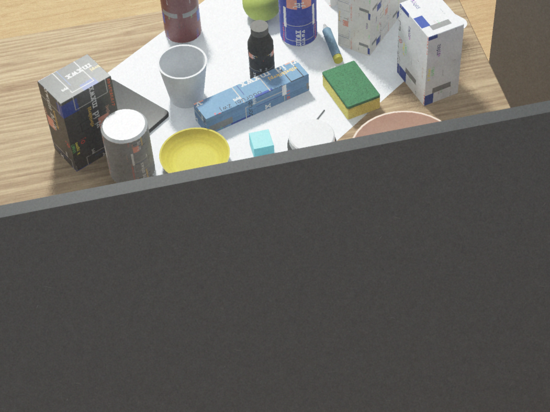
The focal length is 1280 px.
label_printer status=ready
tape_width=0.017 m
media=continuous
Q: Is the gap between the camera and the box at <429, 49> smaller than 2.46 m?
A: yes
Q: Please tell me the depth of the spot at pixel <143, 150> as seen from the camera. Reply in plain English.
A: It's about 2.02 m away.
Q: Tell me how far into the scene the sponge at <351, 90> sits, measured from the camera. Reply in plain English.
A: About 2.15 m from the camera.
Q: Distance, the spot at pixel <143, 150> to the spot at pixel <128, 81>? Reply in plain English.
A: It comes to 0.25 m.
